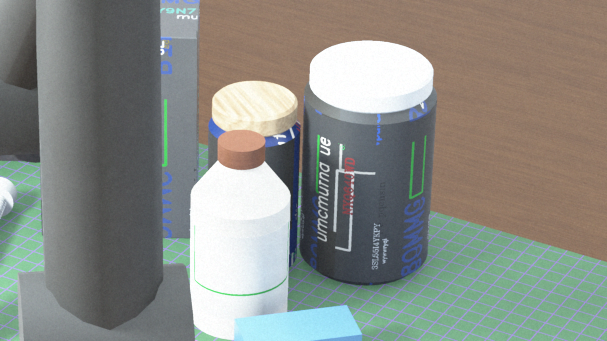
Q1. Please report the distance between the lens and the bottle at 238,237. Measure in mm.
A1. Around 1498 millimeters

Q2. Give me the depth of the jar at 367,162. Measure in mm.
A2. Around 1545 millimeters

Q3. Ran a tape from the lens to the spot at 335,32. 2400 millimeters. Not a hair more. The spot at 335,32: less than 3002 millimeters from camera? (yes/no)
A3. Yes

